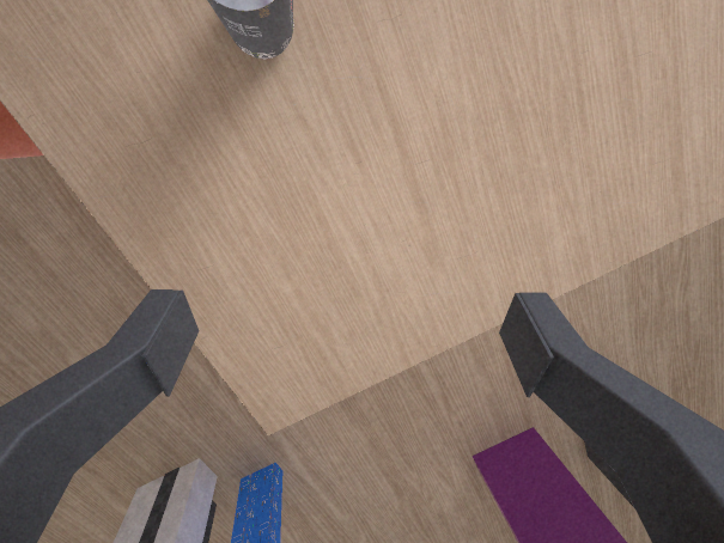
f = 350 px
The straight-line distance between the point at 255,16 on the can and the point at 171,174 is 0.179 meters.
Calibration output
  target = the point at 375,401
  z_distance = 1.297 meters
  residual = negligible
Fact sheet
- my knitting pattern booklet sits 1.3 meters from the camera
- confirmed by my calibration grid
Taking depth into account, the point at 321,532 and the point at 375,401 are 0.728 meters apart.
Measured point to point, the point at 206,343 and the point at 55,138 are 0.217 meters apart.
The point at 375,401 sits 1.297 meters from the camera.
